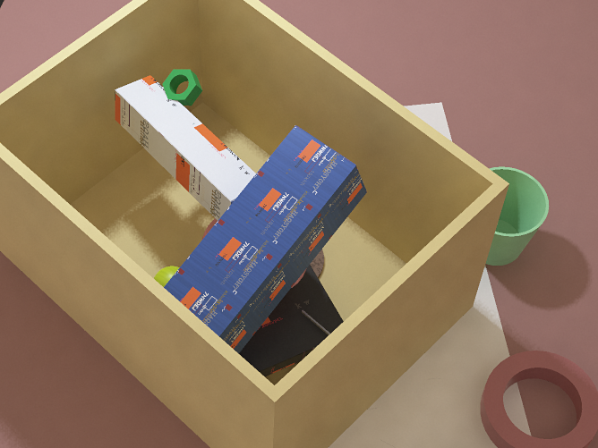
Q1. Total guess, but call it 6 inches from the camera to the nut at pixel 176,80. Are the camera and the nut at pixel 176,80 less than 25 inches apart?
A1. no

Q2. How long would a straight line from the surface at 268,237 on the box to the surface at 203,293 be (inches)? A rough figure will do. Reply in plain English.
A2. Close to 3 inches.

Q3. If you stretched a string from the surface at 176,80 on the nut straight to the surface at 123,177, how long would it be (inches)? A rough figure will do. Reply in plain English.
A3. Around 7 inches.

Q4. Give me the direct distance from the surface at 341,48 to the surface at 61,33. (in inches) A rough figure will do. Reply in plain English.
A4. roughly 13 inches

